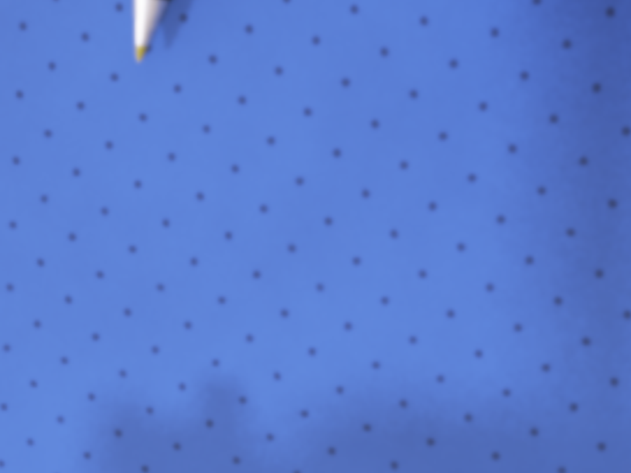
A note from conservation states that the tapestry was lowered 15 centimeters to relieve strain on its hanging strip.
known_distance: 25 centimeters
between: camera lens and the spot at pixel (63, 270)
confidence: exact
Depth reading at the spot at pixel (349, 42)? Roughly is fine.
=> 22 centimeters.
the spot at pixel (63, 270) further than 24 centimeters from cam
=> Yes.
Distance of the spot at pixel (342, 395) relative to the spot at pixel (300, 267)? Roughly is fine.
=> 3 centimeters.
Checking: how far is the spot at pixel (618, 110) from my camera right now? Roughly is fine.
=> 21 centimeters.
